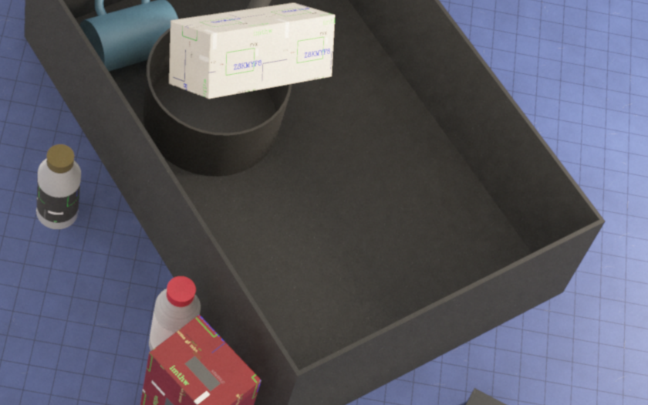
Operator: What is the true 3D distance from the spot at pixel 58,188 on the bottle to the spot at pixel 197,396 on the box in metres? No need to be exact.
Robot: 0.3 metres
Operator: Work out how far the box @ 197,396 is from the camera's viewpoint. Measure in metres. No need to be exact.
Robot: 1.7 metres
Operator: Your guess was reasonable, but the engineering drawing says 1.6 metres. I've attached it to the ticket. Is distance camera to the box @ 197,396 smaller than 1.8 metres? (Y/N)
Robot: Y
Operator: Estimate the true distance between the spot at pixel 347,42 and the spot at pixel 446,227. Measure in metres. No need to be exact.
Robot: 0.3 metres
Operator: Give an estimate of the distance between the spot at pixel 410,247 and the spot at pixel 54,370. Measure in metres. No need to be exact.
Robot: 0.4 metres
